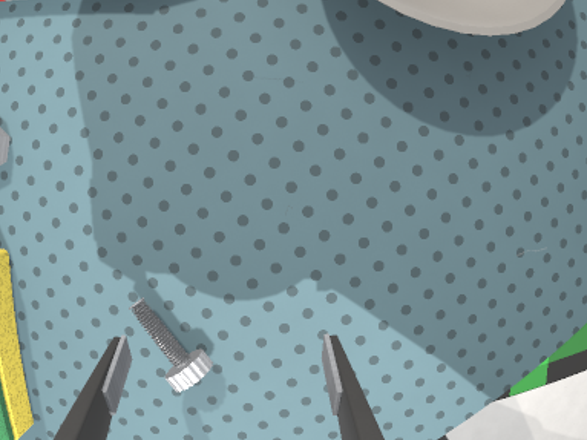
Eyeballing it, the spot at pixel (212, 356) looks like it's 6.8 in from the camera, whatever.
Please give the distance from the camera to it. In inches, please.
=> 6.4
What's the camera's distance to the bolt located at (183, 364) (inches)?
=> 5.9
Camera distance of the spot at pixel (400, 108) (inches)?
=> 6.1
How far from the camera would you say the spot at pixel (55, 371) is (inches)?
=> 6.4
